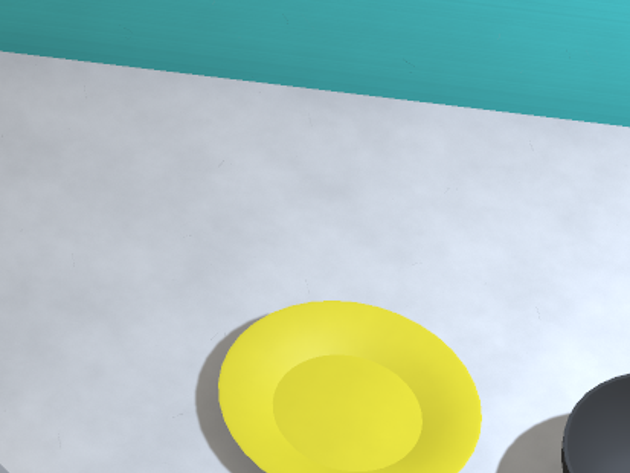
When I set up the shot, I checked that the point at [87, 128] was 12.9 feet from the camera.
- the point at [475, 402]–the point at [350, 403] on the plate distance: 0.4 feet
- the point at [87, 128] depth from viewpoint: 12.9 feet
